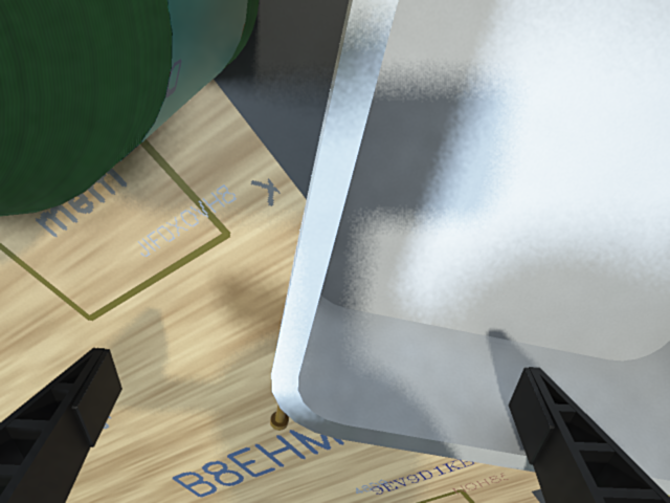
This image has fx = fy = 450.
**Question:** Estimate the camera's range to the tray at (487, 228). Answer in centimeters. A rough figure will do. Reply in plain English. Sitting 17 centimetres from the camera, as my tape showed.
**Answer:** 17 centimetres, as you mentioned.

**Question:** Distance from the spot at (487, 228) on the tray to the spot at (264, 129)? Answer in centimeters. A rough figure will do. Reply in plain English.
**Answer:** 9 centimetres

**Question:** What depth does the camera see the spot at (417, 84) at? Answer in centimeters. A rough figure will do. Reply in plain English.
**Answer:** It's 14 centimetres away.

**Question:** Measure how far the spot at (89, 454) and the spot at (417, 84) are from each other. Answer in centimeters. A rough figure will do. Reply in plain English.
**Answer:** 27 centimetres

